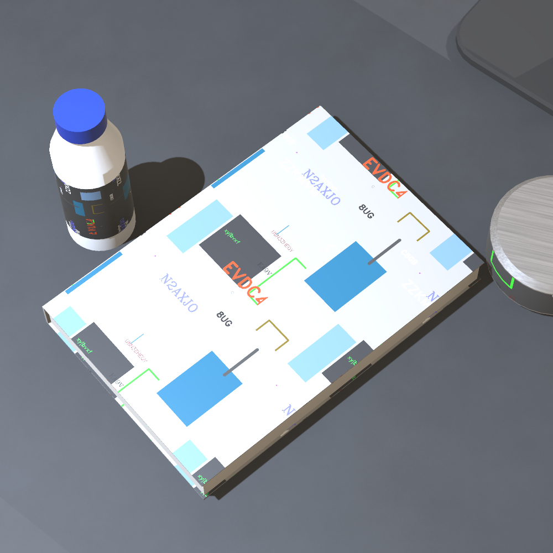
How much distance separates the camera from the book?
1022 millimeters
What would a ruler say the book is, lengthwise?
225 millimeters
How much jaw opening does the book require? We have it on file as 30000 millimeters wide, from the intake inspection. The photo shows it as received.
30000 millimeters can't be right. It looks like about 155 millimeters.
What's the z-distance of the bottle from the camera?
984 millimeters
